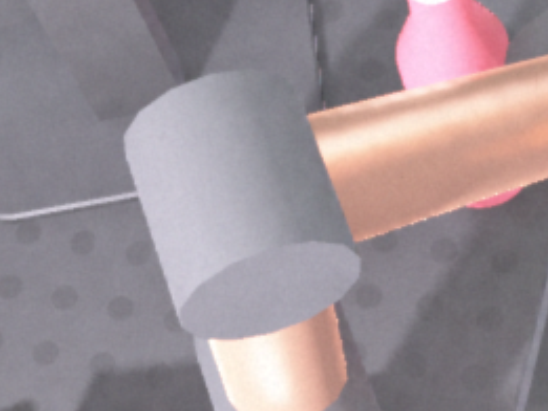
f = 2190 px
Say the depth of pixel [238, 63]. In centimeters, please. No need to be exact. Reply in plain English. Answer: Pixel [238, 63] has a depth from the camera of 133cm.
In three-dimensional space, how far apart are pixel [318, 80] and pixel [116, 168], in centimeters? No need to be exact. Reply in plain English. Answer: The distance from pixel [318, 80] to pixel [116, 168] is 13cm.
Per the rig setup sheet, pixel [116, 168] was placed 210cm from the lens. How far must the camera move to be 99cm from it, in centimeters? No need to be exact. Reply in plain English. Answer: That comes to 111cm.
